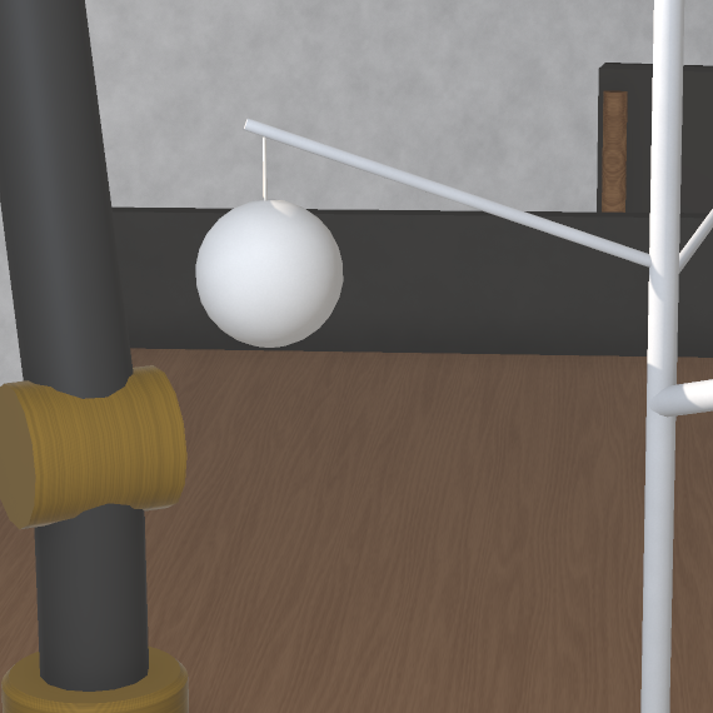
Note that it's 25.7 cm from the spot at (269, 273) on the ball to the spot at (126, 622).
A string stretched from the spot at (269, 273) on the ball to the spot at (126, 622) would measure 25.7 cm.
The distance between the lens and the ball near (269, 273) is 100.5 cm.
